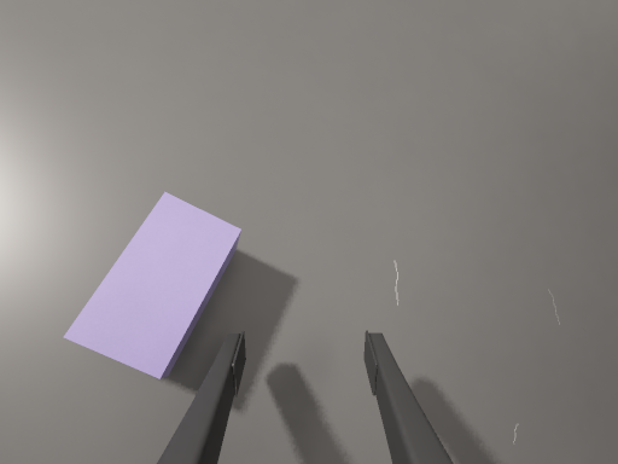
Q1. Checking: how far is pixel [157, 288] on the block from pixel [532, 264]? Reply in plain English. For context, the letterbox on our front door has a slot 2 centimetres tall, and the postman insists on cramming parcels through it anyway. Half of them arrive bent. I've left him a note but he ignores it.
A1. 21.2 centimetres or so.

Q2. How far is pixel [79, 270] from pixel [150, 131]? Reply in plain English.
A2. Roughly 7.4 centimetres.

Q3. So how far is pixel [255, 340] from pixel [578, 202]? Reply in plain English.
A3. My estimate is 24.3 centimetres.

